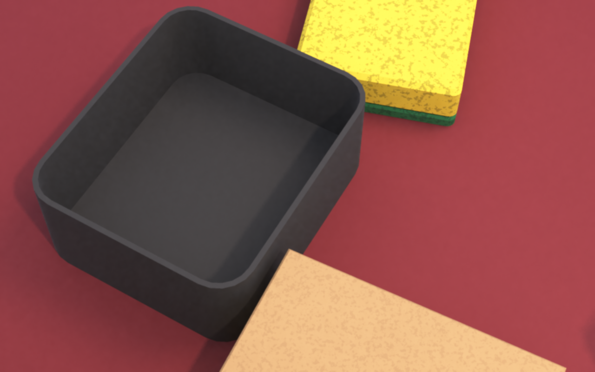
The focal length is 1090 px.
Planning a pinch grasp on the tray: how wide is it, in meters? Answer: ~0.1m
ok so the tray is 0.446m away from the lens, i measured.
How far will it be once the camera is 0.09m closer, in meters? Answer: 0.356m
